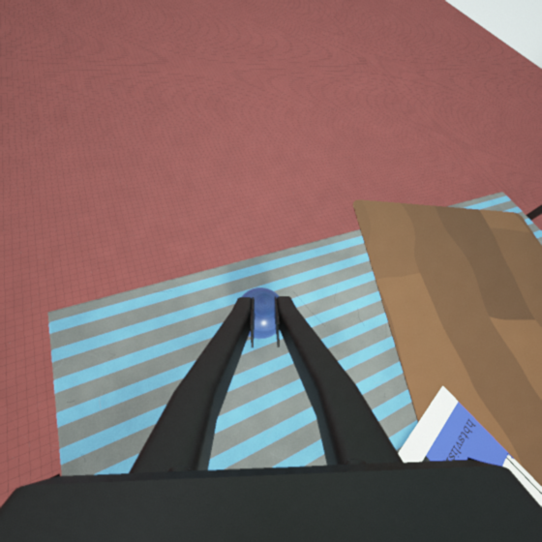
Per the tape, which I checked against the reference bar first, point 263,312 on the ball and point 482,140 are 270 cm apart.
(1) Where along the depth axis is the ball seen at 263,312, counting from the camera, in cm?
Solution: 19.6 cm
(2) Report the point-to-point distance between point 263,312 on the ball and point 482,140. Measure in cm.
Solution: 270 cm
